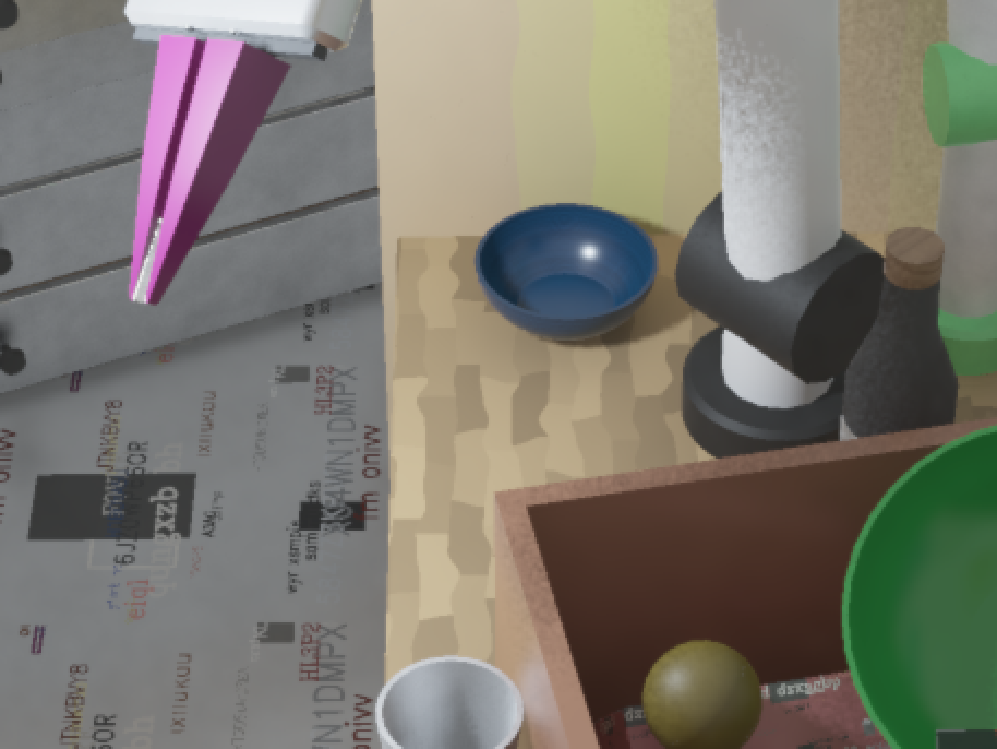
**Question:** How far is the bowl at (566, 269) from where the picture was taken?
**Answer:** 1.9 m

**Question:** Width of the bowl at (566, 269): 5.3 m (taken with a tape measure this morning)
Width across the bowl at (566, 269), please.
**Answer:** I think there's been a mix-up: it looks like 0.1 m, not 5.3 m.

